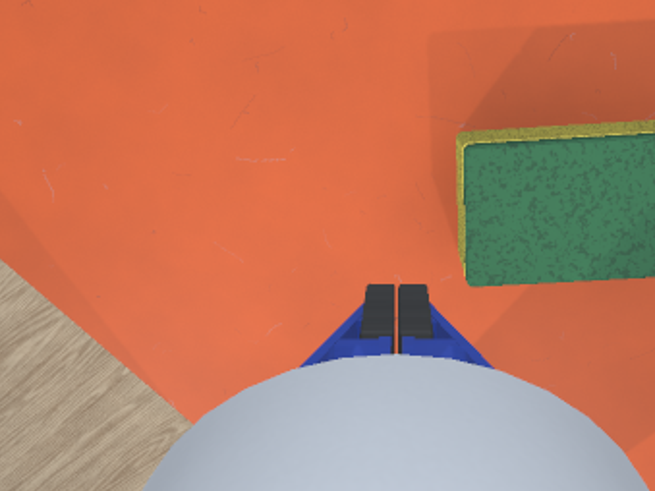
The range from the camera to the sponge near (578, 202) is 199mm.
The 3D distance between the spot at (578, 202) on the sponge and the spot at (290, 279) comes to 132mm.
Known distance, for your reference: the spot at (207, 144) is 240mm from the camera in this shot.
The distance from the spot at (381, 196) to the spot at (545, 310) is 96mm.
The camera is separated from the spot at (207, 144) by 240mm.
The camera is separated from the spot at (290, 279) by 260mm.
